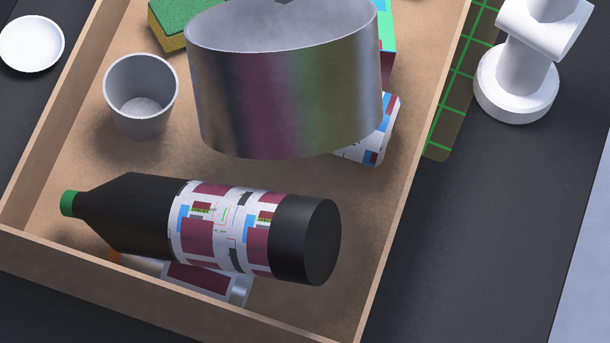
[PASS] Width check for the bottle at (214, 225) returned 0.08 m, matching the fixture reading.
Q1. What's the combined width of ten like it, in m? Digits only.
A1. 0.8

